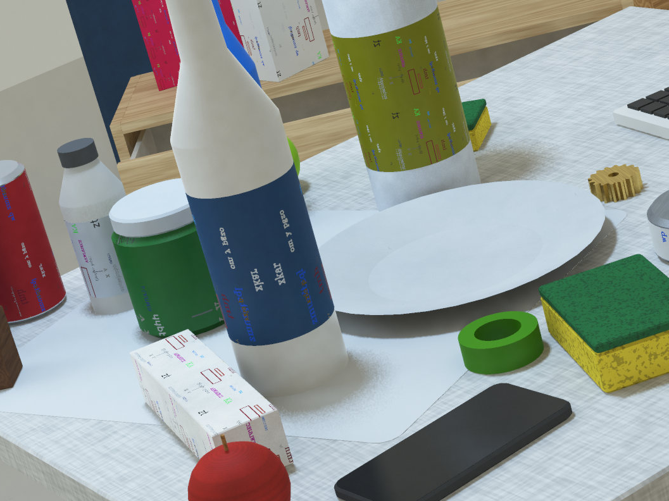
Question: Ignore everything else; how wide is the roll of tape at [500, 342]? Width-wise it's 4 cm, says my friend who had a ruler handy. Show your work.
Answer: Real span = 4.0 cm (from the question)
So the width is 4.0 cm.
